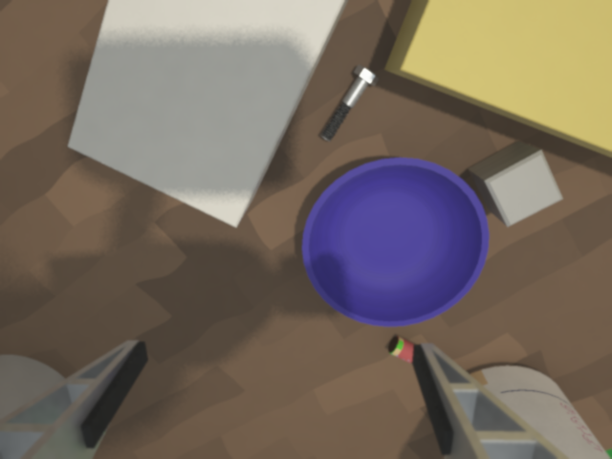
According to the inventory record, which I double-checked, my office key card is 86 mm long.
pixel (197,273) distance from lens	218 mm.
